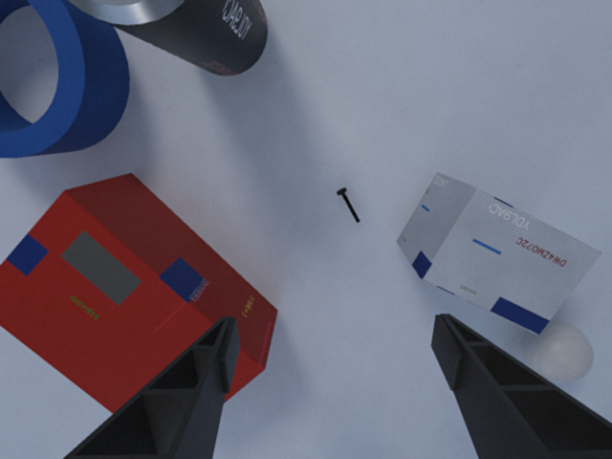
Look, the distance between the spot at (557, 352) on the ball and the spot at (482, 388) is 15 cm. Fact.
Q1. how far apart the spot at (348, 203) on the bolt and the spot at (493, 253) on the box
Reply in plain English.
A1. 8.1 cm

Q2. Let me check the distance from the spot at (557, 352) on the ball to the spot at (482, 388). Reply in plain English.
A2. From what you told me, 15 cm.

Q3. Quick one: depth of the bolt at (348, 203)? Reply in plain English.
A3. That's 21.2 cm.

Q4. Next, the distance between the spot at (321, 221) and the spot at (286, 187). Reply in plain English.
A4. 2.9 cm

